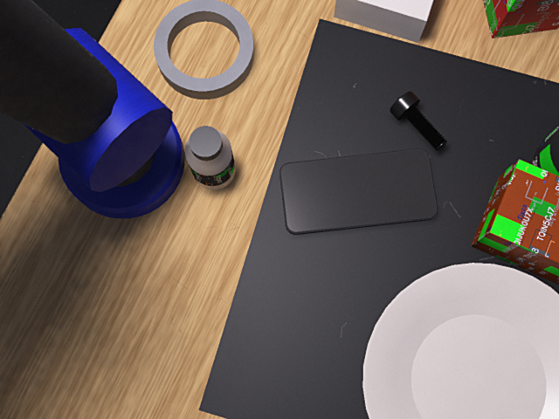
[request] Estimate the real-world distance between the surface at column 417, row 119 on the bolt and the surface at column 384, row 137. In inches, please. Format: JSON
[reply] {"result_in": 1.6}
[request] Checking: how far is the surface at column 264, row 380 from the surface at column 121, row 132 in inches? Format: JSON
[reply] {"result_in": 11.5}
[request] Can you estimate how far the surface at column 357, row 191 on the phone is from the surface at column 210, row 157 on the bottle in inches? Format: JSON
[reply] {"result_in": 6.4}
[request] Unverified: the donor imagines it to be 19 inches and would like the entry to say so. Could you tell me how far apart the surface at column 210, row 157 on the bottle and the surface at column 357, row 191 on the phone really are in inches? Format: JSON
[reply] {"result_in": 6.4}
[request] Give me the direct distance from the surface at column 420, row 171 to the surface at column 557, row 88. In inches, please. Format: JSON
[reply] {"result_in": 7}
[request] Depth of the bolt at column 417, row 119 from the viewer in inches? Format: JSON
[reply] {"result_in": 30.9}
